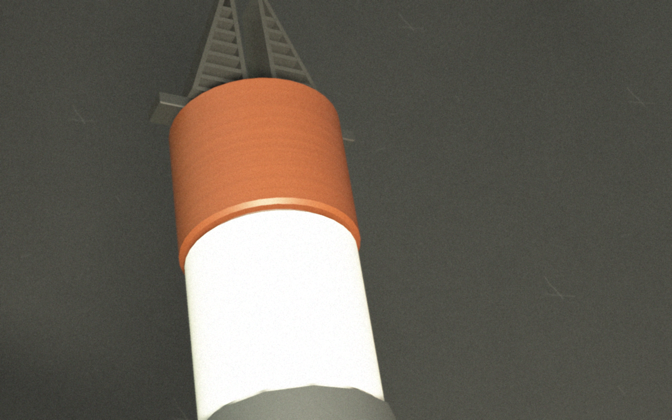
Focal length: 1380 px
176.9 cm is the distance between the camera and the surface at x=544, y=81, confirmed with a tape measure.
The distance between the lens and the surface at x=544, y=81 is 176.9 cm.
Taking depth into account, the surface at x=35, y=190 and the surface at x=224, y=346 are 126 cm apart.
